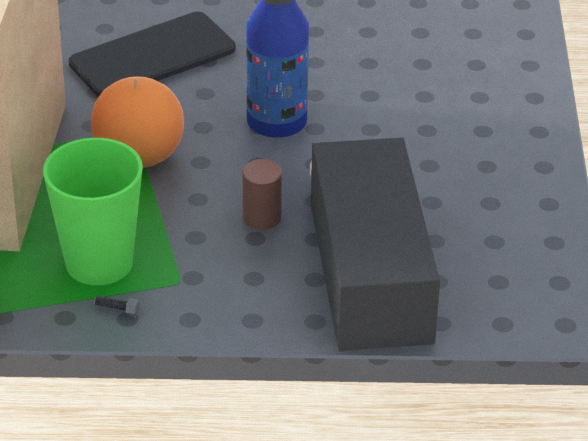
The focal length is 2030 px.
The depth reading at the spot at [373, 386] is 282 cm.
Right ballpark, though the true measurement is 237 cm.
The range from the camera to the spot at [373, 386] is 237 cm.
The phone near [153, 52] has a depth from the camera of 157 cm.
